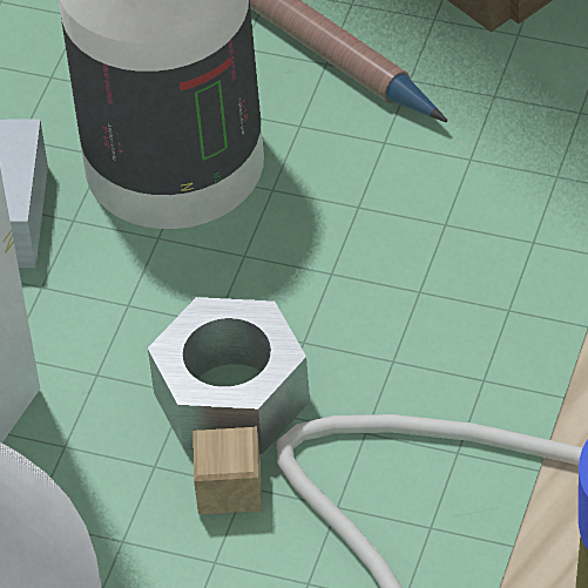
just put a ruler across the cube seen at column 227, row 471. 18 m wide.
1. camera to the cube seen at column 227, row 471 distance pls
942mm.
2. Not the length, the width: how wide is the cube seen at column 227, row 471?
About 18mm, going by the photo. Is 18 m a typo?
